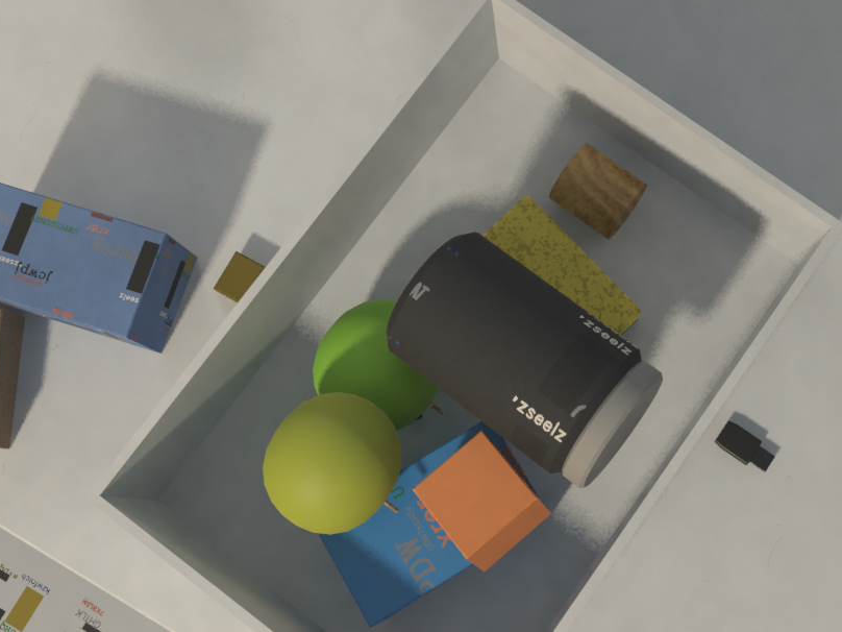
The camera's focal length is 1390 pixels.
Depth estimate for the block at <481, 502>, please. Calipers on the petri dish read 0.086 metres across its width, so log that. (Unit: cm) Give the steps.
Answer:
Physical size ~ 5.0 cm
Edges: (446, 531), (516, 472)
Size in the image = sqrt((516 - 446)**2 + (531 - 472)**2) = 92 px
Distance from the camera = focal length * physical size / size in the image = 1390 * 5.0 / 92 = 75.5 cm
